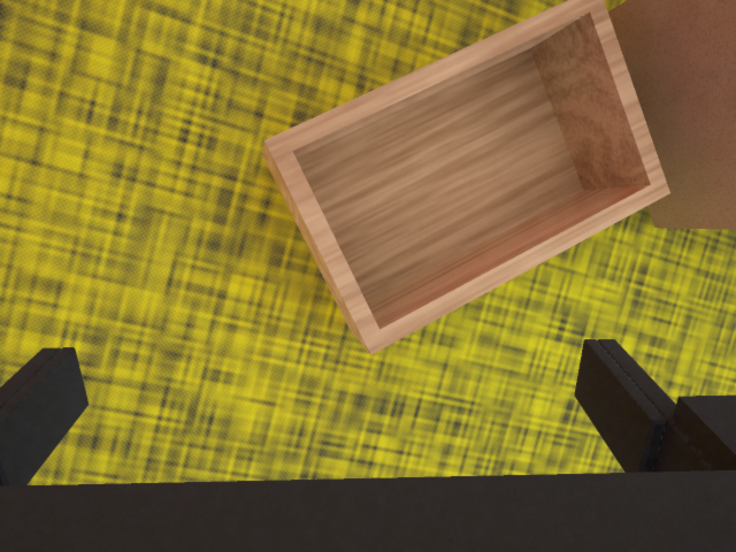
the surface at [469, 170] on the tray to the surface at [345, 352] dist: 0.107 metres.
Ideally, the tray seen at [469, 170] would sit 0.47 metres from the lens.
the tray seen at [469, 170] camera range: 0.253 metres.
